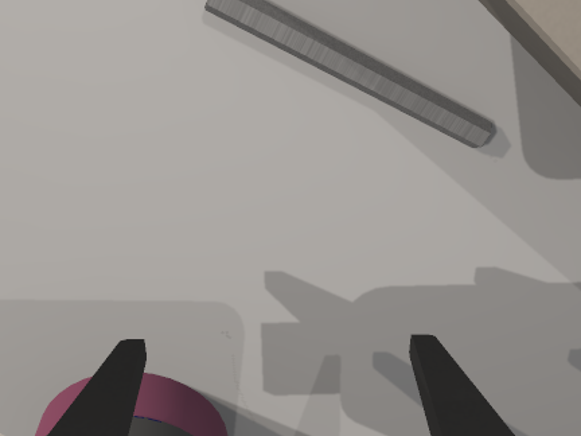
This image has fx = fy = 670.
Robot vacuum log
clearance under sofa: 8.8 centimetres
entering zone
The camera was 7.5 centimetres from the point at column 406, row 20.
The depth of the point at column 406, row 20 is 7.5 centimetres.
